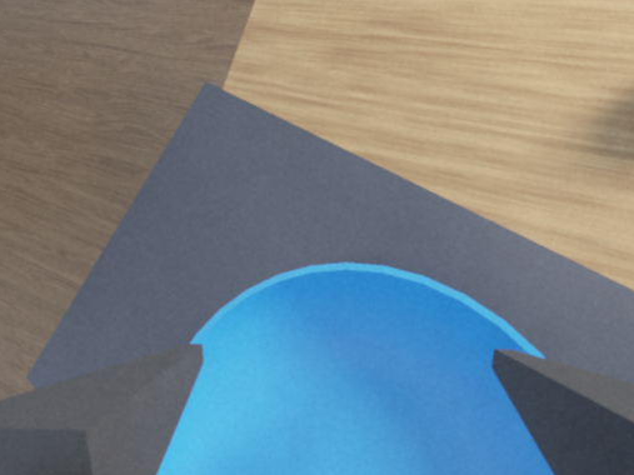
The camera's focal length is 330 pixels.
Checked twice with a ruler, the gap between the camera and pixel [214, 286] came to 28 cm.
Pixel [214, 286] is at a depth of 28 cm.
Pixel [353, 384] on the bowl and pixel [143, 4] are 237 cm apart.
